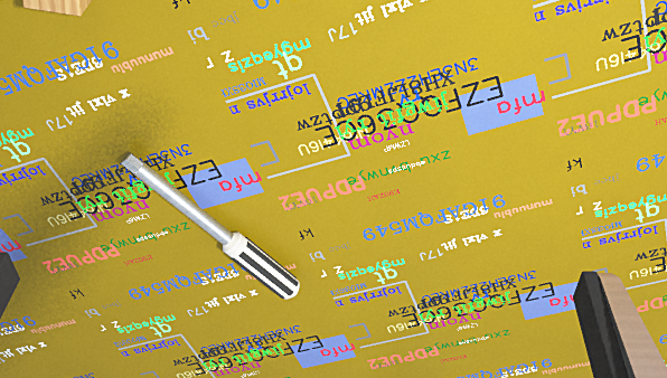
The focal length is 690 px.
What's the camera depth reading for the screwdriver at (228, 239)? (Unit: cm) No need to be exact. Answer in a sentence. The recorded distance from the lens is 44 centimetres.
The z-distance from the camera to the screwdriver at (228, 239) is 44 centimetres.

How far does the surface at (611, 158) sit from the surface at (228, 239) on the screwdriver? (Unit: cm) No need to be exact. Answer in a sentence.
A straight line from the surface at (228, 239) on the screwdriver to the surface at (611, 158) would be 24 centimetres long.

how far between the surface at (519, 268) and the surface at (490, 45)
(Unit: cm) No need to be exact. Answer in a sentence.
Measured point to point, the surface at (519, 268) and the surface at (490, 45) are 17 centimetres apart.

